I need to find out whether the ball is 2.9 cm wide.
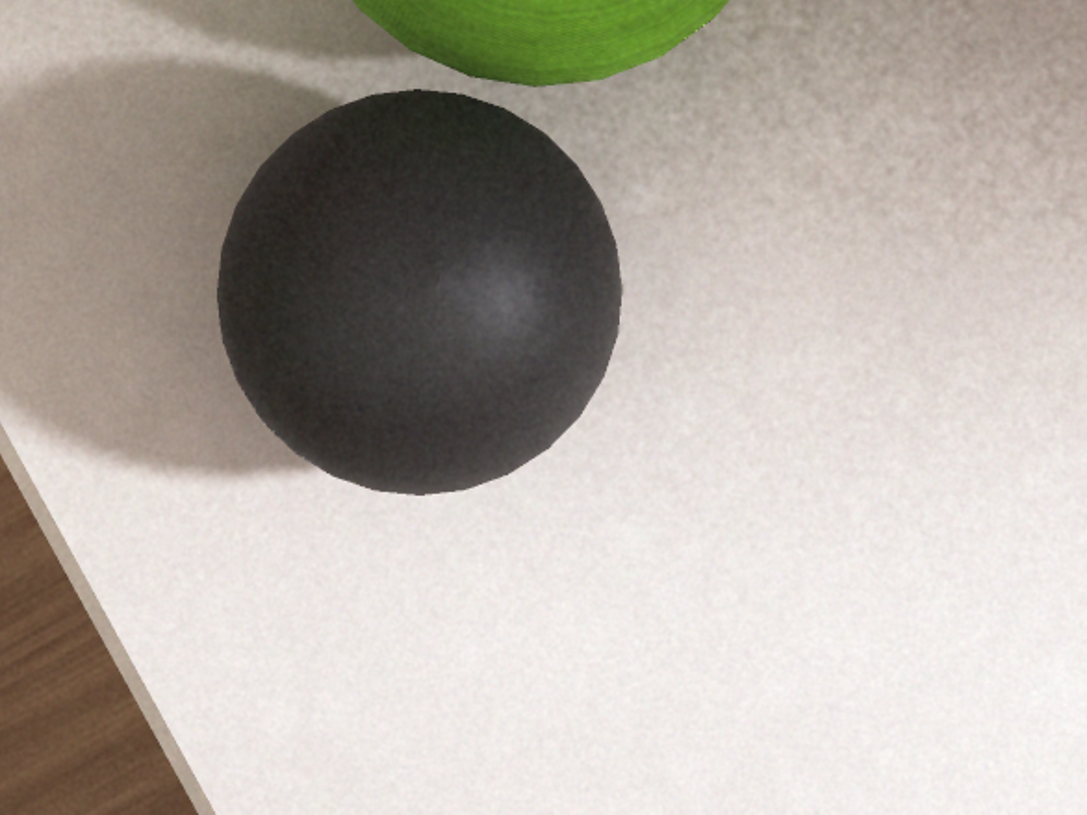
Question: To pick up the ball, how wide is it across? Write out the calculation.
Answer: Depth ≈ 65.0 cm
Edges: (276, 149), (561, 434)
Span in pixels = √((561 - 276)² + (434 - 149)²) = 403 px
Focal length ≈ 5350 px
Actual span = depth · span in pixels / focal length = 65.0 · 403 / 5350 = 4.9 cm
